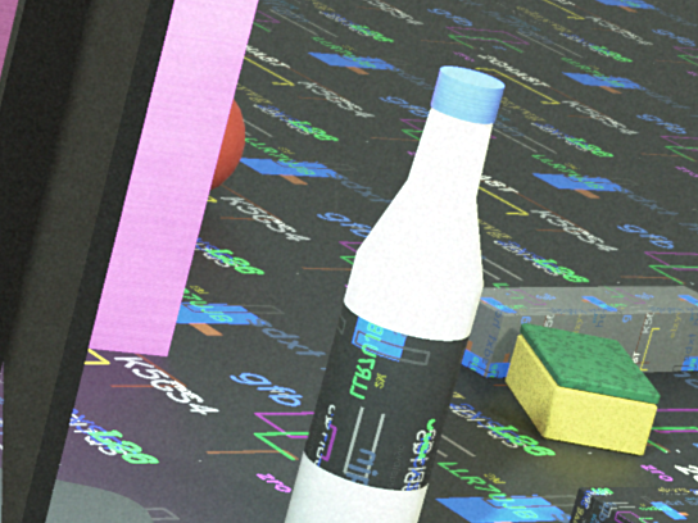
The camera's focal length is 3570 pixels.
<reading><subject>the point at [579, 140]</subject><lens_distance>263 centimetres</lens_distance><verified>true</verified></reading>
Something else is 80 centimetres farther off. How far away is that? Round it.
343 centimetres
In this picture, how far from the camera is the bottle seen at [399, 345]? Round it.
162 centimetres
